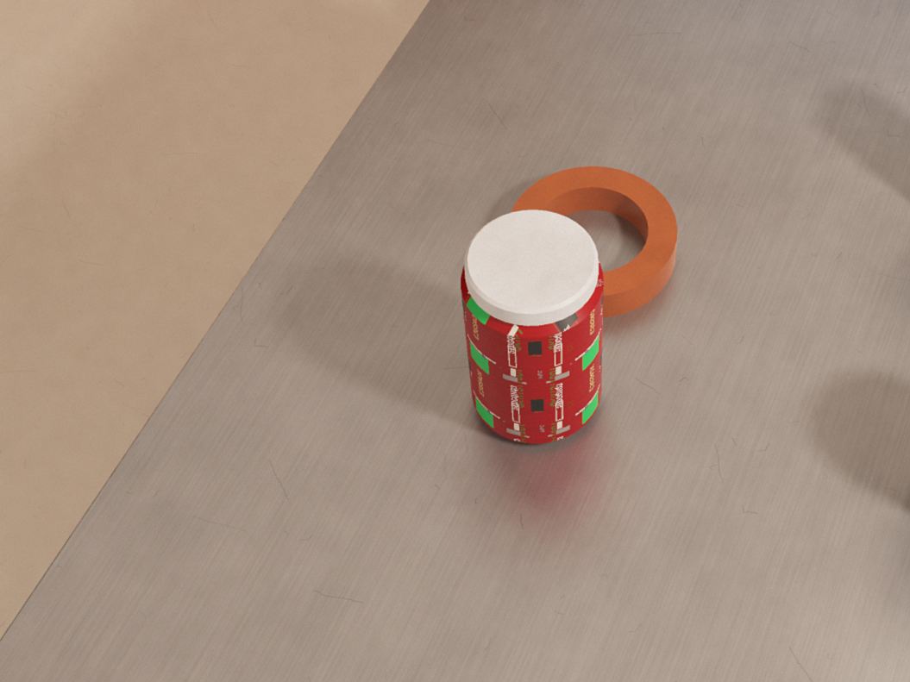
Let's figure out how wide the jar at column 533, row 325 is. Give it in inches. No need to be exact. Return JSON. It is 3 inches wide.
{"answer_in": 3}
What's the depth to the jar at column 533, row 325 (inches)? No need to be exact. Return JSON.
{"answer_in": 32}
